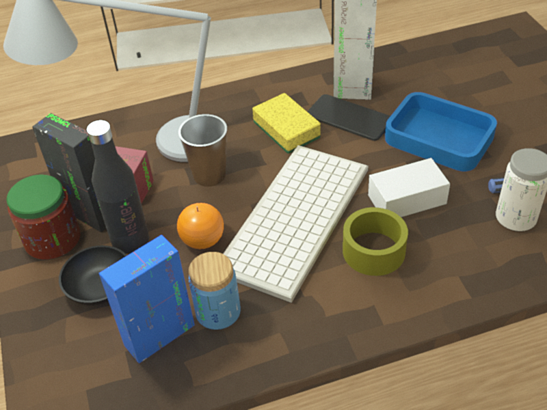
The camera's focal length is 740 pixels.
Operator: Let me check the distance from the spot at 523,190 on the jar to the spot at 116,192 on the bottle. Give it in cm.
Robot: 58.7 centimetres
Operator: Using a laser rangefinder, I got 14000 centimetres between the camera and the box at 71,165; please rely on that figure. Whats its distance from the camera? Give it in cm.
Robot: That 14000 centimetres doesn't fit this picture. I'd estimate 109.2 centimetres.
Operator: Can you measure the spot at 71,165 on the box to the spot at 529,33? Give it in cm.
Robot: 96.3 centimetres
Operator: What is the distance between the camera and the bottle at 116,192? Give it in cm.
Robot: 105.3 centimetres
